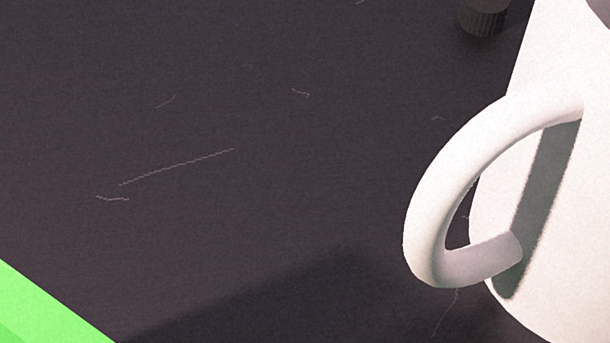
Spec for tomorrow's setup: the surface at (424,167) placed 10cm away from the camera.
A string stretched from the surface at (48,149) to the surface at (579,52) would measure 18cm.
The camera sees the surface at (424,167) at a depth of 31cm.
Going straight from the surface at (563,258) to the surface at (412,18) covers 13cm.
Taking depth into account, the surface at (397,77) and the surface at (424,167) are 4cm apart.
